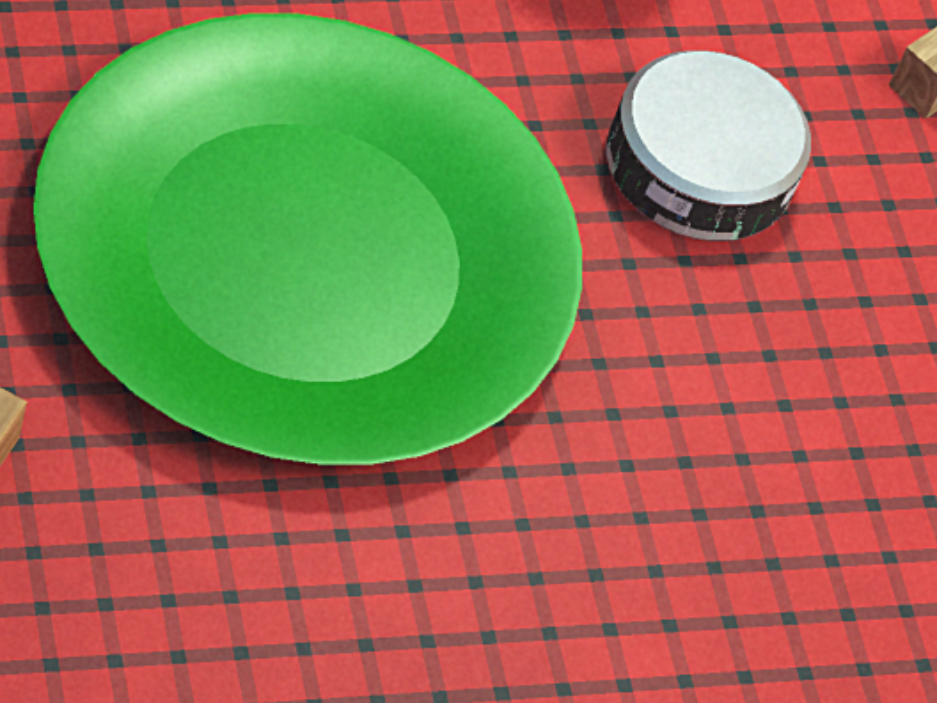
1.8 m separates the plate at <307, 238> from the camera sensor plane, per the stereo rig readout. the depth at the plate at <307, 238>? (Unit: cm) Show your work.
Distance = 180.0 cm (your figure)
No estimate is needed, so the answer is 180.0 cm.
